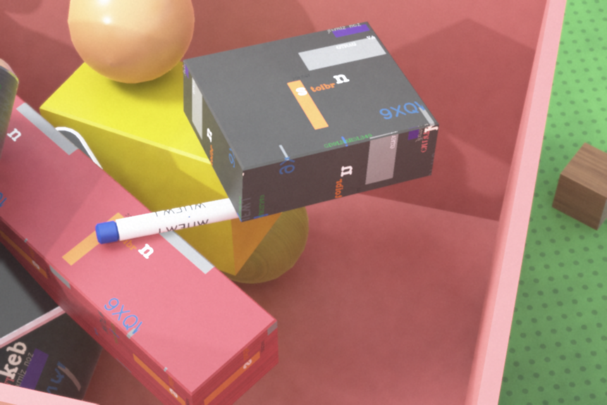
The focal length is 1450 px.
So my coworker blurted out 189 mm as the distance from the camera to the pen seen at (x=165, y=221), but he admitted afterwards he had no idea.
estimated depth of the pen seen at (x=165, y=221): 585 mm
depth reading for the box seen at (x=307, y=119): 585 mm
